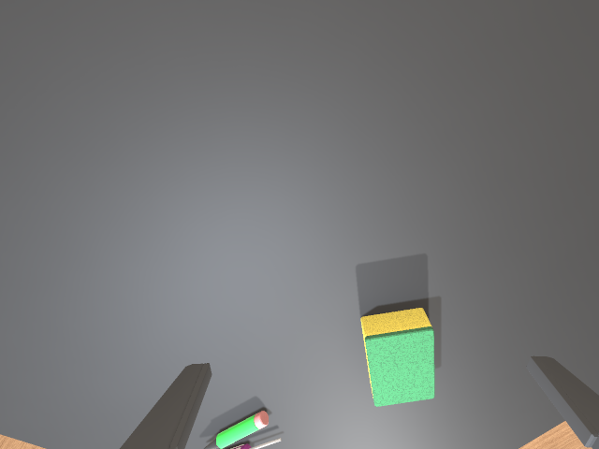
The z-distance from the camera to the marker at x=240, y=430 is 0.418 meters.
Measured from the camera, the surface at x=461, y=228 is 0.294 meters away.
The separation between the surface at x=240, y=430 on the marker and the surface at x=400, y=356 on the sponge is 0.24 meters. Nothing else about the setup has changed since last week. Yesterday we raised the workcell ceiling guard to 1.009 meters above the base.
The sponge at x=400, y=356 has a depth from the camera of 0.308 meters.
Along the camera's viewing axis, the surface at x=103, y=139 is 0.262 meters out.
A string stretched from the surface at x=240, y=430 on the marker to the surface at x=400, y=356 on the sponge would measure 0.24 meters.
